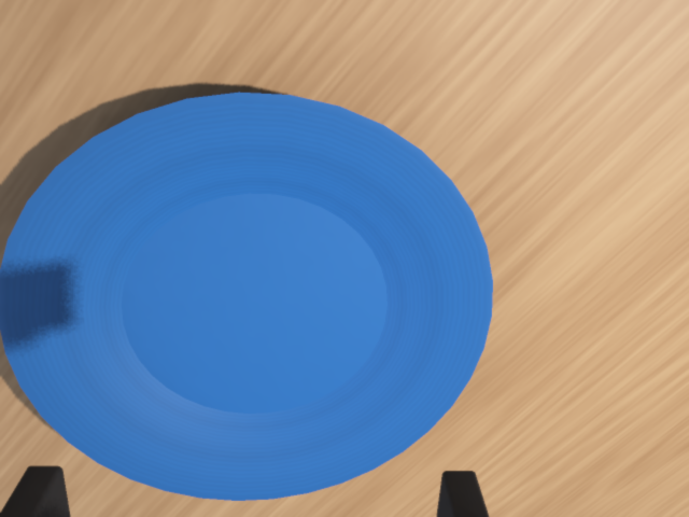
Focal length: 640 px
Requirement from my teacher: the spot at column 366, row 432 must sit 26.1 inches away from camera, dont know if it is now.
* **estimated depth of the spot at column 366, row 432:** 11.4 inches
